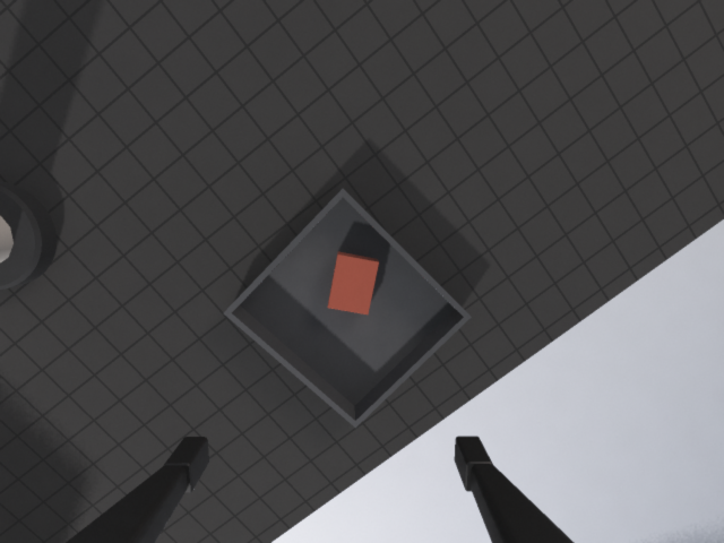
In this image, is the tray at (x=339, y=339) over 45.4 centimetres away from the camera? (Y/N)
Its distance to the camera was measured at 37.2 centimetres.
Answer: N
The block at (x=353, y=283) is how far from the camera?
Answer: roughly 34.3 centimetres
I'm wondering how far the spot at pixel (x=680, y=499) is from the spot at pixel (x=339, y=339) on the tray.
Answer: roughly 194.3 centimetres
